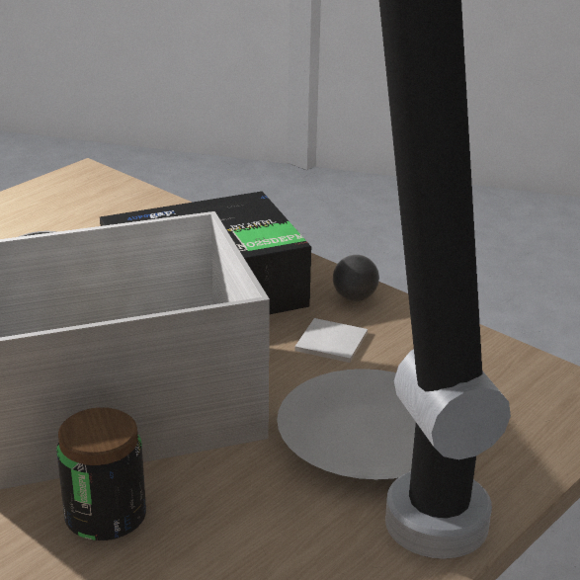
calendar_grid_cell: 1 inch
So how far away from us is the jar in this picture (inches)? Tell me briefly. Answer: About 40.4 inches from the camera.
